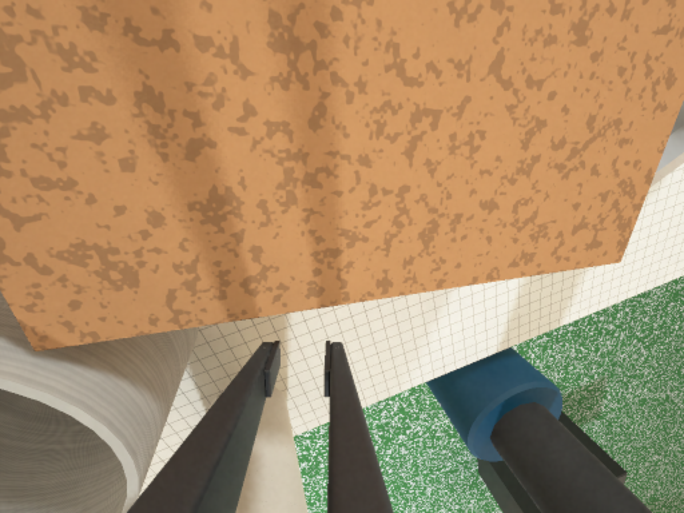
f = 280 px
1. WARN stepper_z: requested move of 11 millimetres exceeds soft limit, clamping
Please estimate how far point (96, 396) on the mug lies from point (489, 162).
Point (96, 396) on the mug and point (489, 162) are 127 millimetres apart.
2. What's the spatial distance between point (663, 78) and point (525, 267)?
Measured point to point, point (663, 78) and point (525, 267) are 66 millimetres apart.
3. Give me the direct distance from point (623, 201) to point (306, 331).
The distance from point (623, 201) to point (306, 331) is 156 millimetres.
